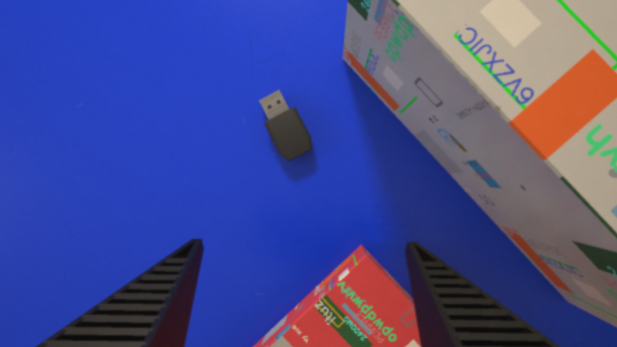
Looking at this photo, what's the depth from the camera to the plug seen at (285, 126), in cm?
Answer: 19.1
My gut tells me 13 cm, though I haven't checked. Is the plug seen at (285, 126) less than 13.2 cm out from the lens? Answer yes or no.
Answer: no
